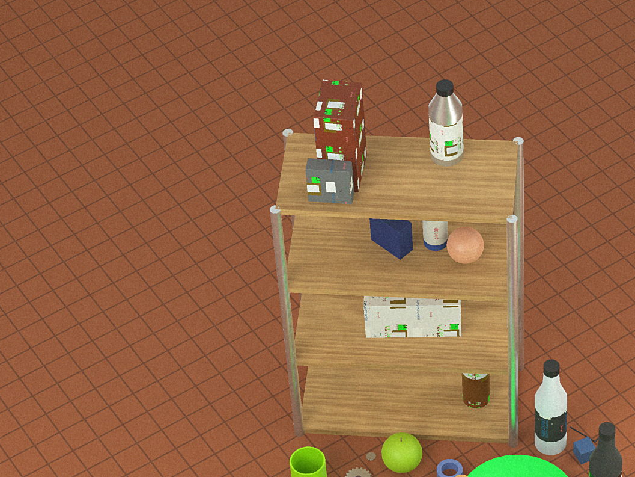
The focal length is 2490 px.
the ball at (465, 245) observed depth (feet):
14.6
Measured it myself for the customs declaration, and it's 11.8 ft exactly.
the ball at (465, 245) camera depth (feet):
11.8
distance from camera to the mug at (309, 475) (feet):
12.3
